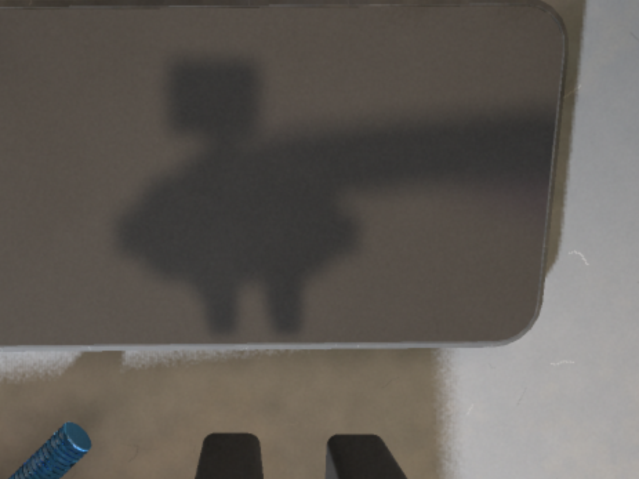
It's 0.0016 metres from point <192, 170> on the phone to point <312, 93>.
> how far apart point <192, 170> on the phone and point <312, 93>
Roughly 0.027 metres. The 0.0016 metres figure must have the wrong number or unit.
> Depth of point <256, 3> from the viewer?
0.13 metres
